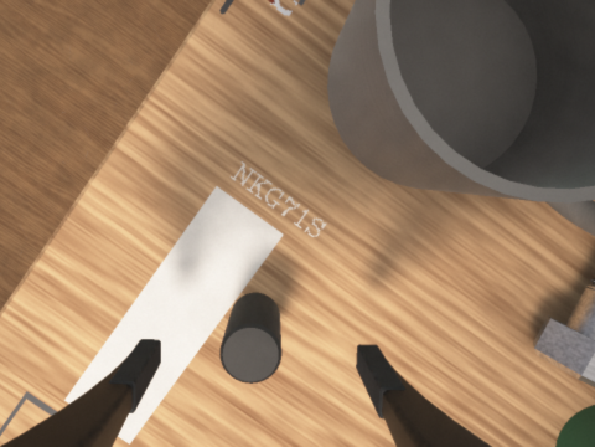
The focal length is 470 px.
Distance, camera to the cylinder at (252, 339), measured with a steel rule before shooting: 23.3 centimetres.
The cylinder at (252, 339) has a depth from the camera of 23.3 centimetres.
